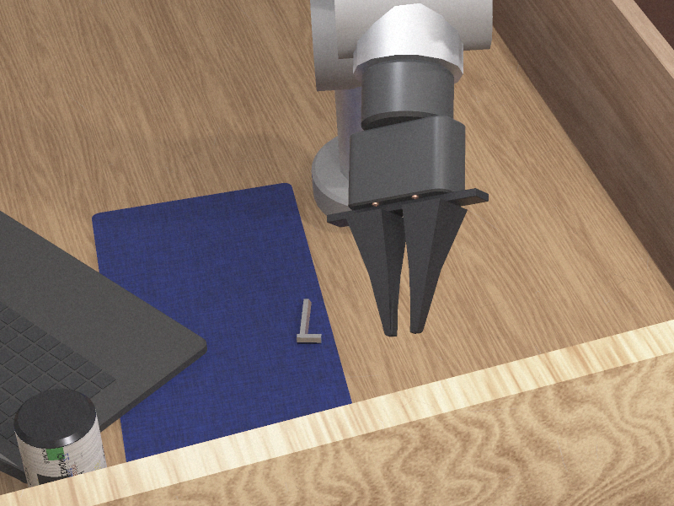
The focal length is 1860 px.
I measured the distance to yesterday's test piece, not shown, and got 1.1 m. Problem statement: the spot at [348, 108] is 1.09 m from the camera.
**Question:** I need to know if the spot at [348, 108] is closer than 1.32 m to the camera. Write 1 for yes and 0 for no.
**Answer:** 1

